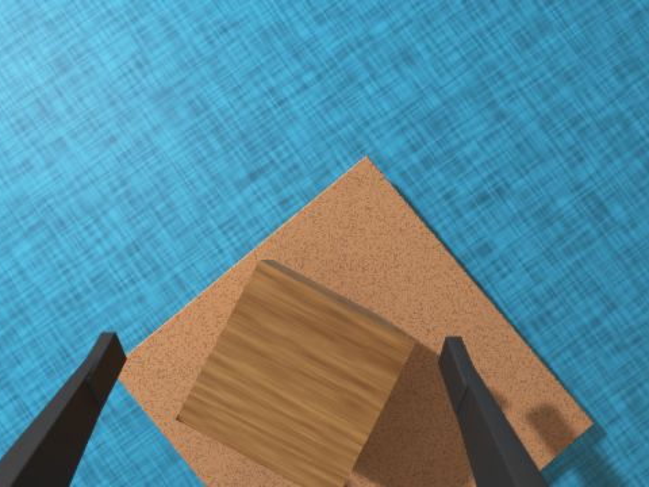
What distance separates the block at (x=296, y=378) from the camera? roughly 13 centimeters
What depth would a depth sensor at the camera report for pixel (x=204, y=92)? roughly 21.6 centimeters
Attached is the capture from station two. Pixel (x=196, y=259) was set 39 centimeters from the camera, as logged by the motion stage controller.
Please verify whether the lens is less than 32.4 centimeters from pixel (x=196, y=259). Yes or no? no
